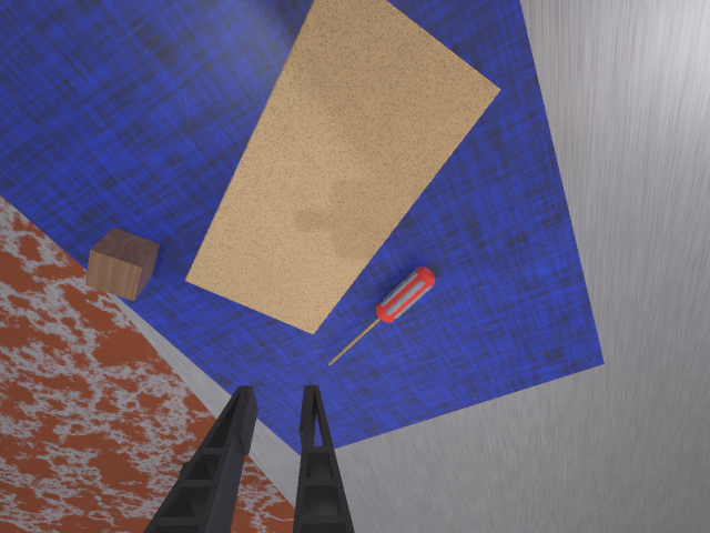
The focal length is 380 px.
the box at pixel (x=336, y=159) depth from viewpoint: 224 mm.
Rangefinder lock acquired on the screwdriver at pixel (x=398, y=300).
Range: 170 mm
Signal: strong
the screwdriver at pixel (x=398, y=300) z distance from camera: 170 mm.
